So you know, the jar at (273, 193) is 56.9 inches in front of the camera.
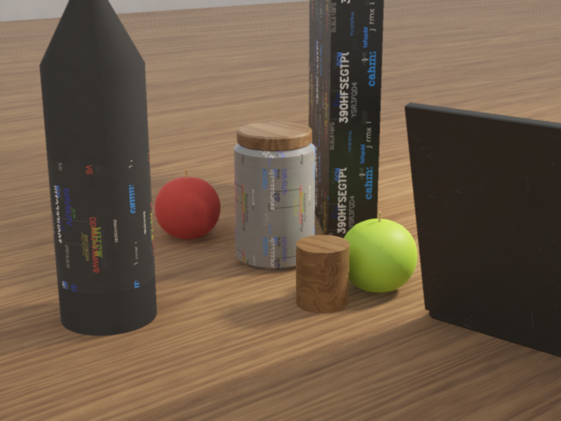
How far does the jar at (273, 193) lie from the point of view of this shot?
From what you told me, 56.9 inches.
